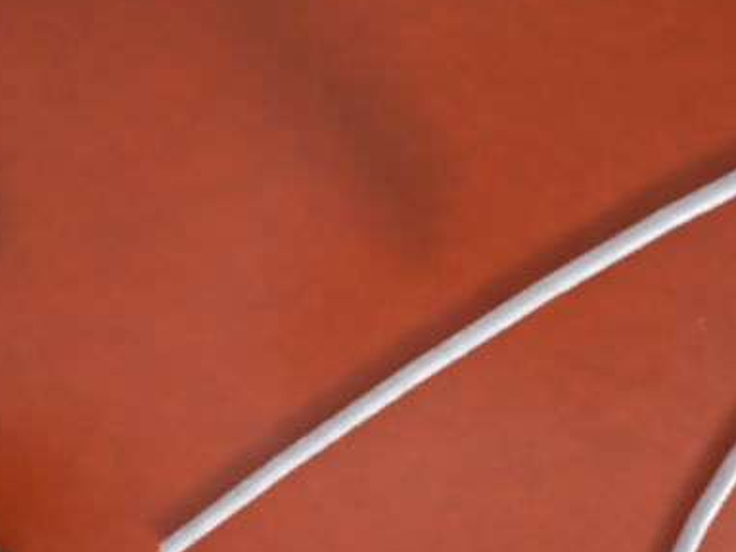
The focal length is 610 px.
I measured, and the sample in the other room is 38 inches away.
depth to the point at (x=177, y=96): 5 inches
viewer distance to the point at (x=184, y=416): 5 inches
